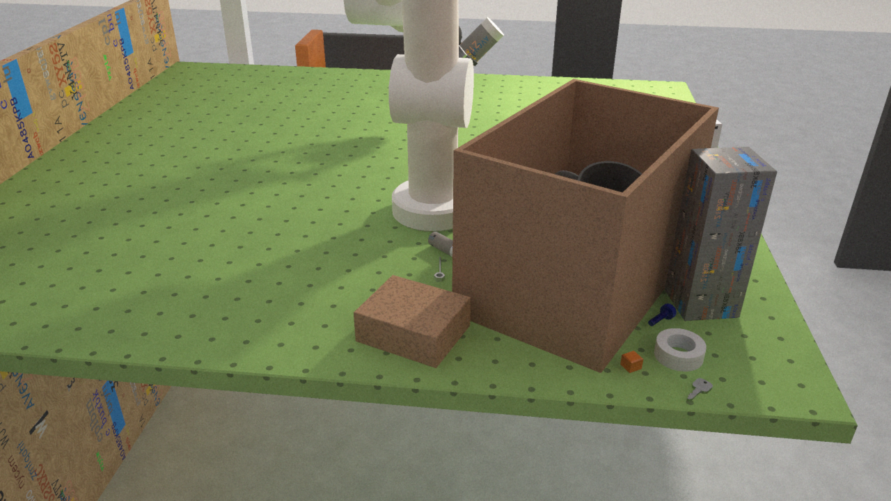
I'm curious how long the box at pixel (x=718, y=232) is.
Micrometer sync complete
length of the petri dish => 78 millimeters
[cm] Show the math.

Depth ≈ 88.2 cm
Edges: (703, 319), (736, 147)
Size in the image = √((736 - 703)² + (319 - 147)²) = 175 px
Focal length ≈ 740 px
Actual size = depth × size in the image / focal length = 88.2 × 175 / 740 = 20.9 cm
